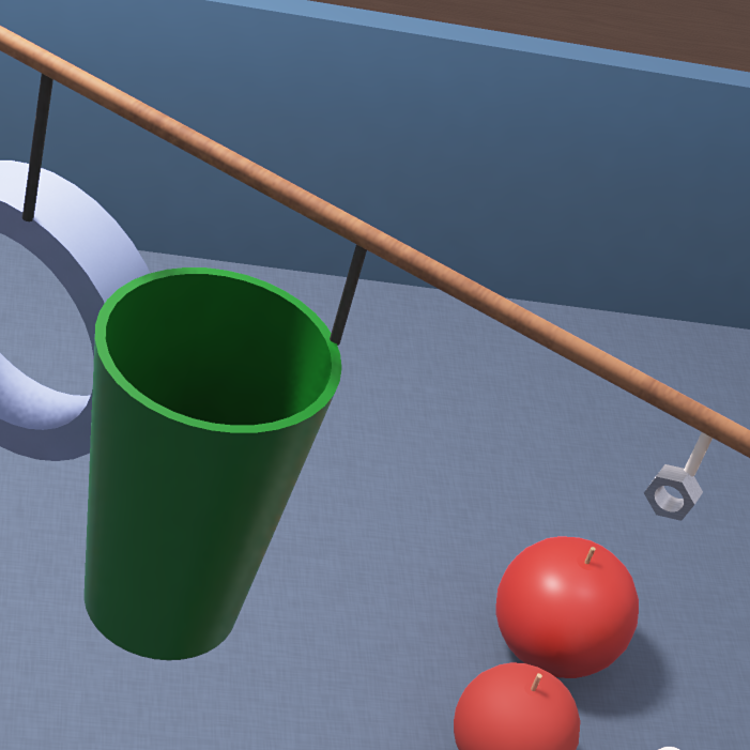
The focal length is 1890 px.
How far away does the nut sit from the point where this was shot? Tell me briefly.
523mm, roughly.
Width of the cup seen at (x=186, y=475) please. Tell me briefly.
62mm
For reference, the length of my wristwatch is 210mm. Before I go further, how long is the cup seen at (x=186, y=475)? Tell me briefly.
122mm.
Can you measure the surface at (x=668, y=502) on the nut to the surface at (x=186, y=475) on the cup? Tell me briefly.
About 134mm, straight-line.
